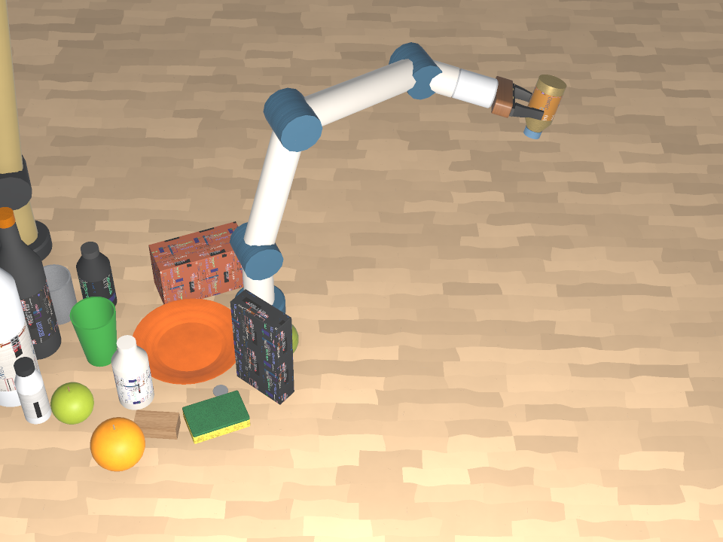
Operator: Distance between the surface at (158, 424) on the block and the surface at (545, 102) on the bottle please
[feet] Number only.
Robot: 3
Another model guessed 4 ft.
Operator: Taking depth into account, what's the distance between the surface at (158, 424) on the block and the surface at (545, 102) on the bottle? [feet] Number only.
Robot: 3
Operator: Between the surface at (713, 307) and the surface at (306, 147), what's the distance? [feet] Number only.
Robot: 3
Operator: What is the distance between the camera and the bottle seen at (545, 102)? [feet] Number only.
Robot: 6
